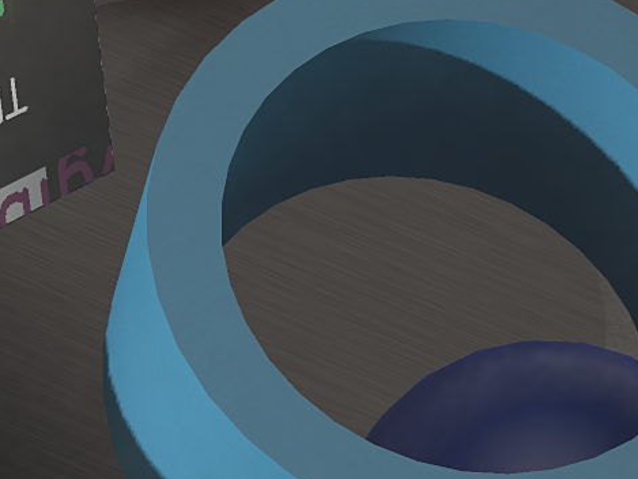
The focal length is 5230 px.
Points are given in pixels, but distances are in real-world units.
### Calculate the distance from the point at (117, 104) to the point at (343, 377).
~6.7 cm

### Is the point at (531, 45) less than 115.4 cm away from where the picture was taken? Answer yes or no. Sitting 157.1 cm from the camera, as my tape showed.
No

